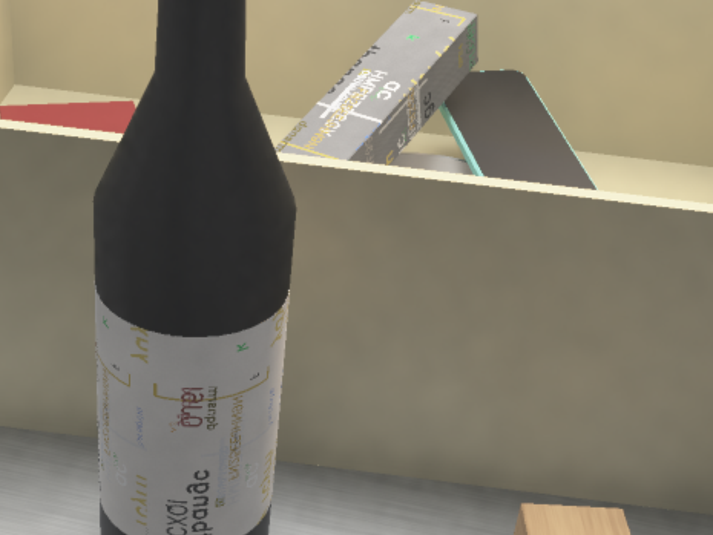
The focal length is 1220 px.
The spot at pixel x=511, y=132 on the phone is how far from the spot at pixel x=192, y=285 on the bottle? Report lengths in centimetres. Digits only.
43.9
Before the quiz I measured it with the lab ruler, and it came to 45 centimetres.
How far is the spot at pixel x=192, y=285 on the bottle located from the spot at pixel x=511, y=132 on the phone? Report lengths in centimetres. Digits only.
45
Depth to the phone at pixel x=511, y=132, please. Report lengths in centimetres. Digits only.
85.2
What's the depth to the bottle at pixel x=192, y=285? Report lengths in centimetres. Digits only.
44.6
